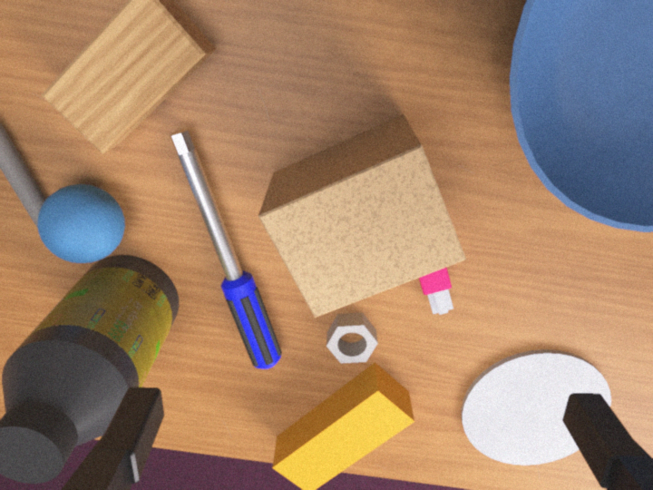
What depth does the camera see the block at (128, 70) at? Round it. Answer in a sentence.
The block at (128, 70) sits 22 cm from the camera.
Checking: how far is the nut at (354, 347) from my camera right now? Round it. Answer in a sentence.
The nut at (354, 347) is at a depth of 31 cm.
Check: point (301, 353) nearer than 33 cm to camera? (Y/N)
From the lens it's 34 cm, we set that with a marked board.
N
